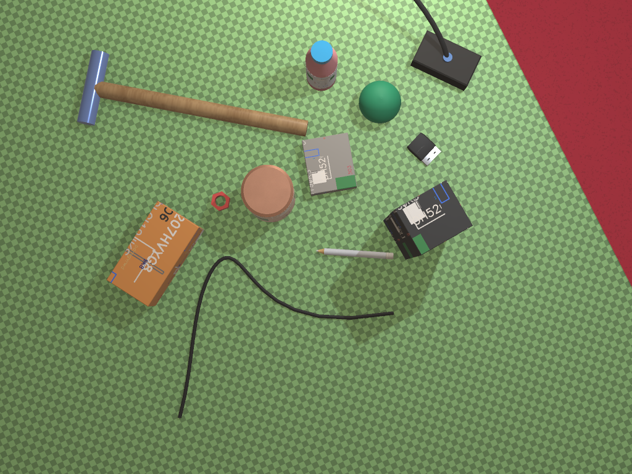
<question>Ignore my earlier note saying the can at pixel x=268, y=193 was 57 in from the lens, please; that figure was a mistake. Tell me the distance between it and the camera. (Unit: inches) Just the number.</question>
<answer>49.2</answer>
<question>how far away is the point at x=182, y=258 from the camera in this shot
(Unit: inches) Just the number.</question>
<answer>52.3</answer>
